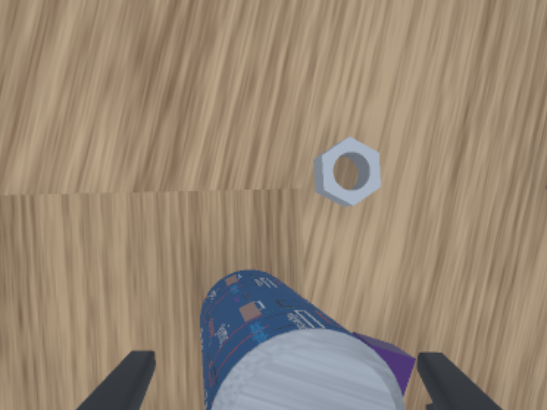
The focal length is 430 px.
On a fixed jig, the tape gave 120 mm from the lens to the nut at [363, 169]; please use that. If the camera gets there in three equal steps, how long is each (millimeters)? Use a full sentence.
Going by the figure you gave, it's 40 mm.
